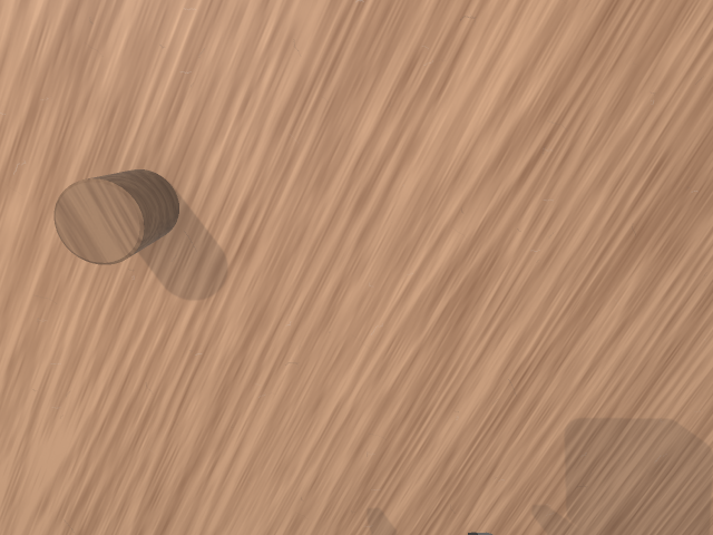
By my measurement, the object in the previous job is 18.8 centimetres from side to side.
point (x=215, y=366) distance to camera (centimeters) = 22.6
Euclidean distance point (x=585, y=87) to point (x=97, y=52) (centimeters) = 19.4
